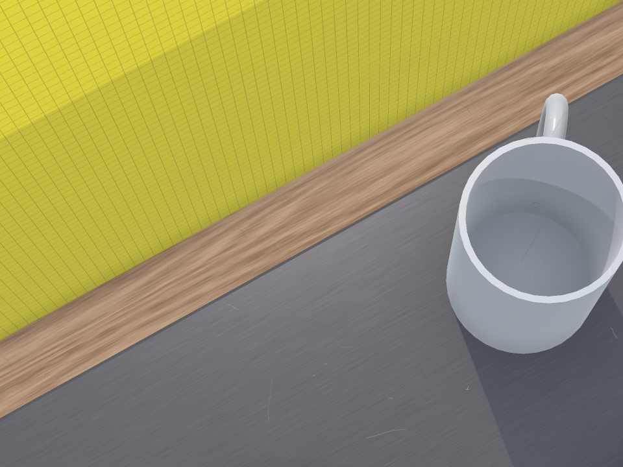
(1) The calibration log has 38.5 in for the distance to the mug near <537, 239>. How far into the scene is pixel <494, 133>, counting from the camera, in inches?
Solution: 81.9 in
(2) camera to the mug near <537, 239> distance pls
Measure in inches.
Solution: 38.5 in
